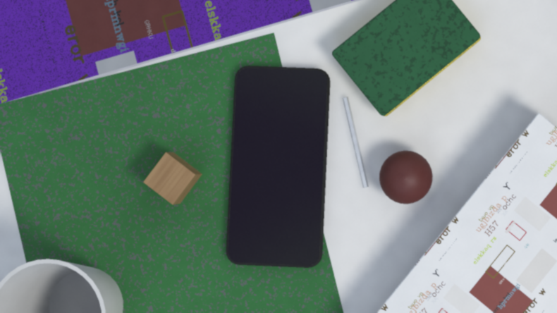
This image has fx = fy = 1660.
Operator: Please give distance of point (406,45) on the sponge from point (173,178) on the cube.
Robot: about 0.21 m
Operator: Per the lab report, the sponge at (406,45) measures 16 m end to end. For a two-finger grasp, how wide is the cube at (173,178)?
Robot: about 0.03 m
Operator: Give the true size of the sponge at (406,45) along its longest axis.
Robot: That 16 m doesn't fit this picture. I'd estimate 0.1 m.
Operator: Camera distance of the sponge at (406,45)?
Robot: about 1.33 m
